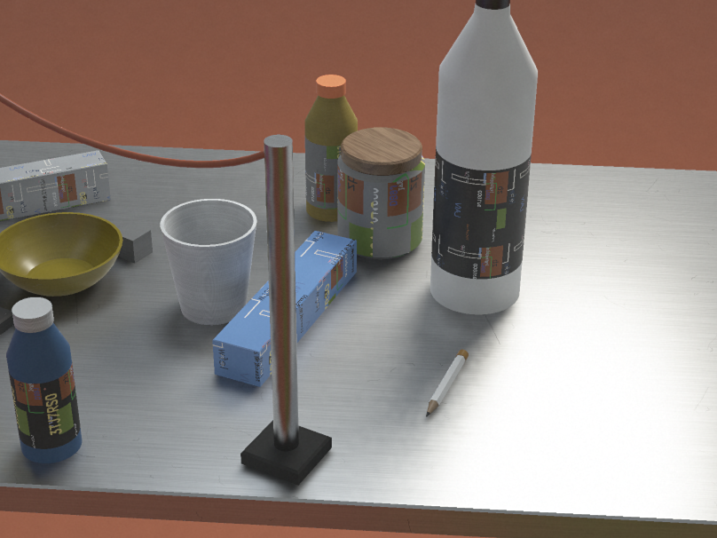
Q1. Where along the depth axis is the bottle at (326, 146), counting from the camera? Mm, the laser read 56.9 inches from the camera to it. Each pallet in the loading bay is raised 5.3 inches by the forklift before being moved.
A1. 56.9 inches.

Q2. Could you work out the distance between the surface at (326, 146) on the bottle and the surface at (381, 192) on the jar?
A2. 4.1 inches.

